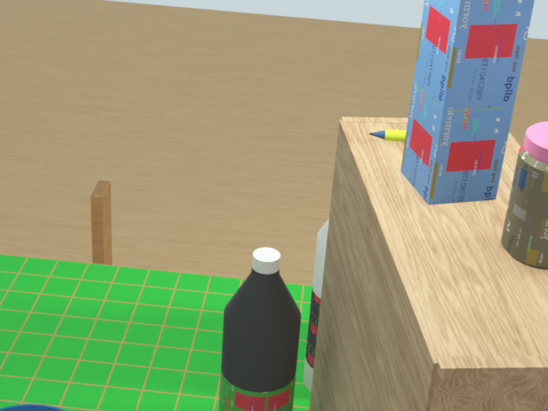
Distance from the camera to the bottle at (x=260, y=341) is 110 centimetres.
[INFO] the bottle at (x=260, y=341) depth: 110 centimetres.
